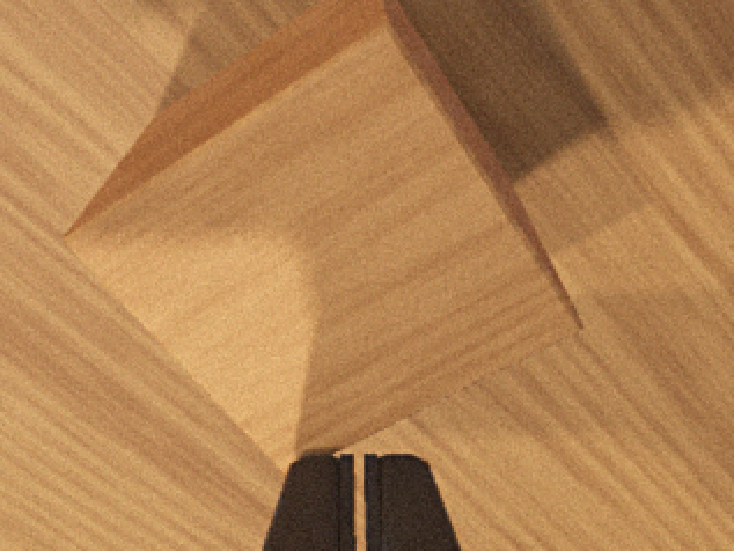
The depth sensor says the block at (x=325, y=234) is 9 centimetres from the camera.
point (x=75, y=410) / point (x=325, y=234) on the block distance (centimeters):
11
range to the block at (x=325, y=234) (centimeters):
9
